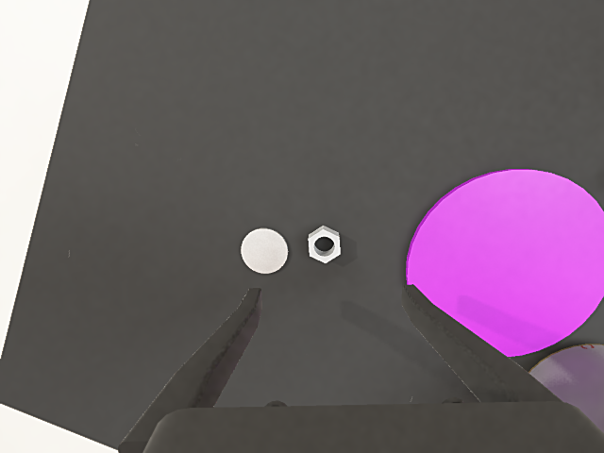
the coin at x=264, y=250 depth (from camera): 19 cm
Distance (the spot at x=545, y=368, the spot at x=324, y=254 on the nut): 13 cm
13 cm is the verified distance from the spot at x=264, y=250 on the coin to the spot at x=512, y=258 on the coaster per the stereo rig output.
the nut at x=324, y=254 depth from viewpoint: 19 cm
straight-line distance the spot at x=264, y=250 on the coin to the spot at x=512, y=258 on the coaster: 13 cm
